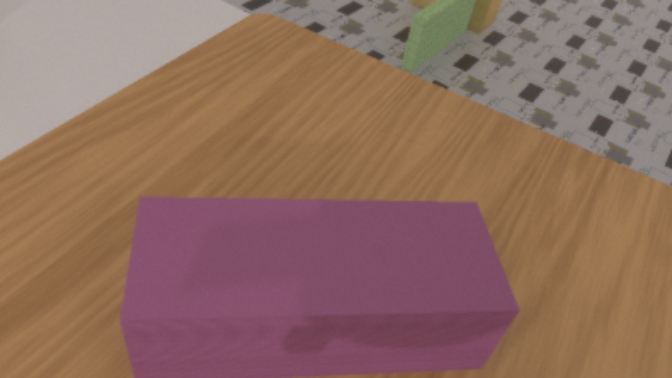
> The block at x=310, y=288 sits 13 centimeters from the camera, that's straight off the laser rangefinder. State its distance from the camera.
13 centimeters
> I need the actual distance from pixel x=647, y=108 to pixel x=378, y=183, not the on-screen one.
171.8 centimeters
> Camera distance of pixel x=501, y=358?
15.7 centimeters
